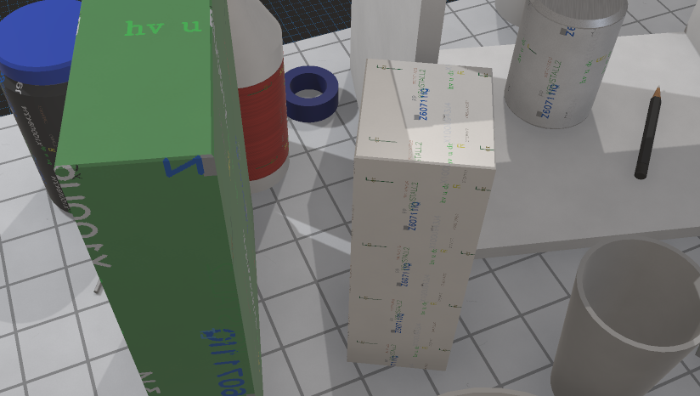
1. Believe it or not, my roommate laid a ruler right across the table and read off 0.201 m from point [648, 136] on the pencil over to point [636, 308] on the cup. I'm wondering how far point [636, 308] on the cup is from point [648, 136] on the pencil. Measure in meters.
0.201 meters
